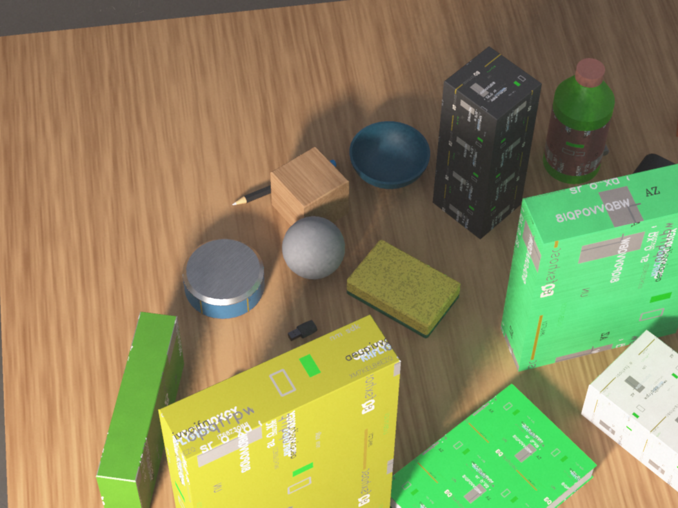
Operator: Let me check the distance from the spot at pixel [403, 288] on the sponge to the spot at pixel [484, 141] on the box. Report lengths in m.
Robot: 0.2 metres
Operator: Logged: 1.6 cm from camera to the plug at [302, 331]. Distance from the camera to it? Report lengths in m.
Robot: About 1.6 metres, going by the photo. Is 1.6 cm a typo?
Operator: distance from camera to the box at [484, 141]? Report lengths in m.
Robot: 1.6 metres
